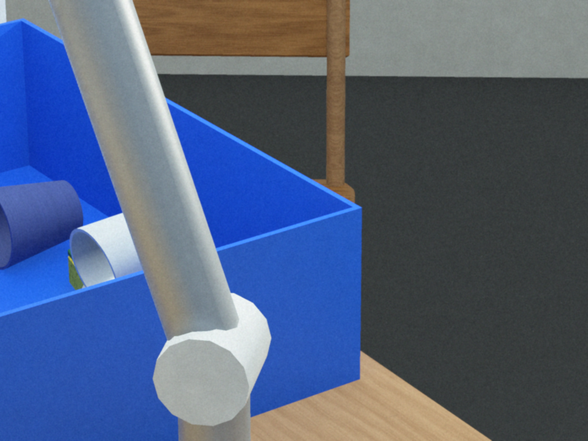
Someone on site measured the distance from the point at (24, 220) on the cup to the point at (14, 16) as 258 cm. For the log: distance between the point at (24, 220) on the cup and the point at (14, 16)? 258 cm.
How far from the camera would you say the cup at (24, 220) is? 192 cm.
